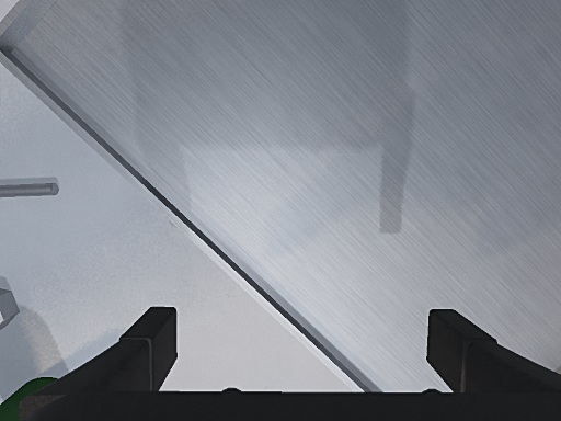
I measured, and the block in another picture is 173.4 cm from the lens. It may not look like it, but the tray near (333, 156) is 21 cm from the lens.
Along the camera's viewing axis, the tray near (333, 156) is 21 cm out.
